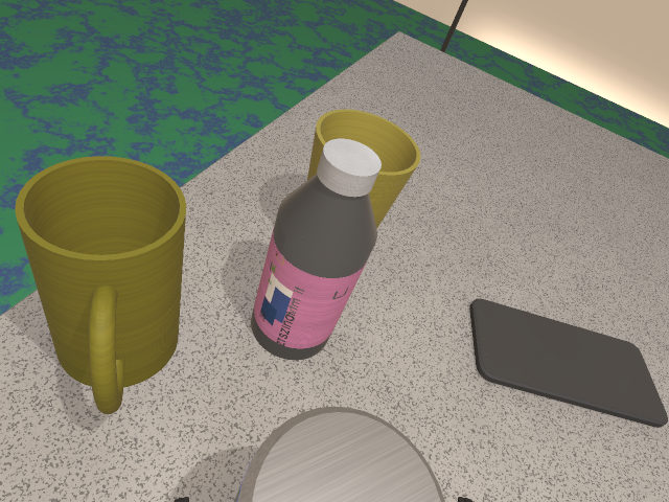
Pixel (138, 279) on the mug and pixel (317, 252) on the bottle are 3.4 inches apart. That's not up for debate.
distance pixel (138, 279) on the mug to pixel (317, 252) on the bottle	3.4 inches
